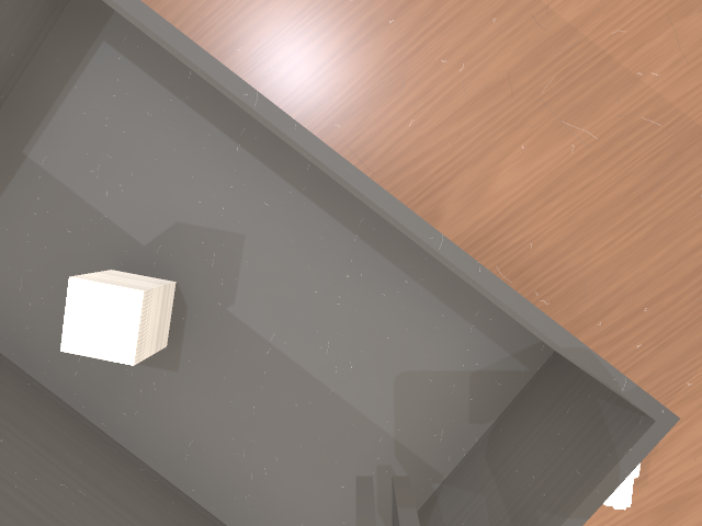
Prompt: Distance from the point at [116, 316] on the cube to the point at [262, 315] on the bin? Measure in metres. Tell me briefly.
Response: approx 0.06 m

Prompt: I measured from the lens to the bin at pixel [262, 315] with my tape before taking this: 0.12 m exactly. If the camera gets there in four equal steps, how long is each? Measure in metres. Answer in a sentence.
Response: It works out to 0.03 m.

